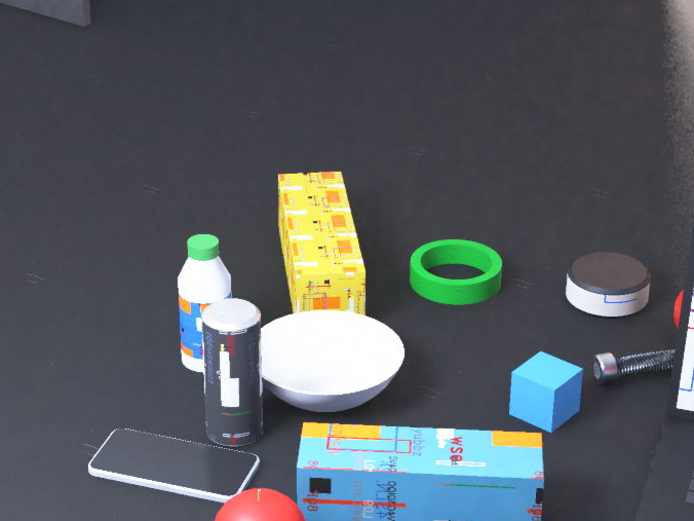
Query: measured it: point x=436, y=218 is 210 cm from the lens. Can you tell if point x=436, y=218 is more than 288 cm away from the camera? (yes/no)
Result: no
